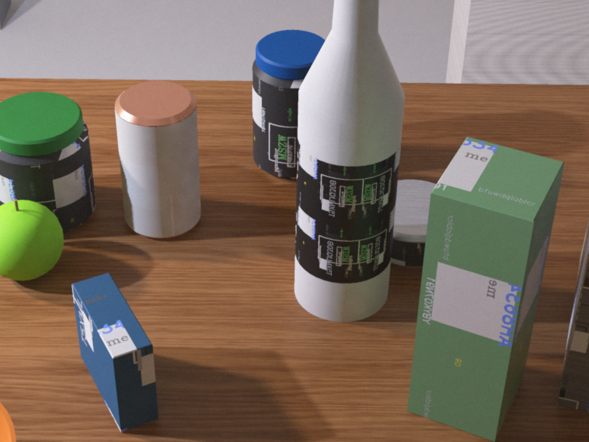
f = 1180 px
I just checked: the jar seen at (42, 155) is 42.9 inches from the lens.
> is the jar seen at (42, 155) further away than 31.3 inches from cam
Yep
